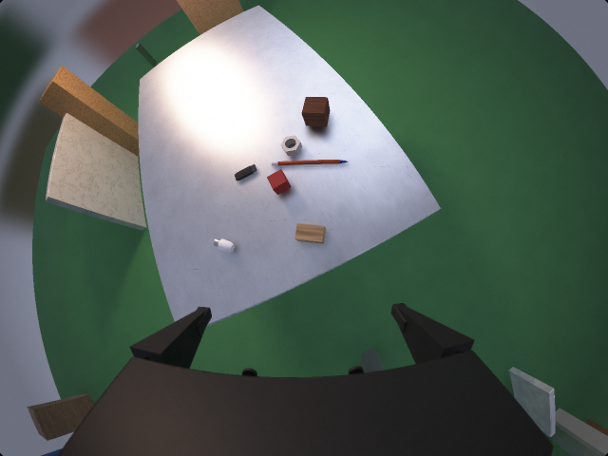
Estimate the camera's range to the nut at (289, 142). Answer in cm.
41.5 centimeters

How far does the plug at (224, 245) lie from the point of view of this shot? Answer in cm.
38.5 centimeters

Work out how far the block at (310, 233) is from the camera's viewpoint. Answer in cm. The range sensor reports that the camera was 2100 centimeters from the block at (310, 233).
About 35.7 centimeters, going by the photo. Is 2100 centimeters a typo?

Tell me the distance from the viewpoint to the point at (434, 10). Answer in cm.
134.9 centimeters

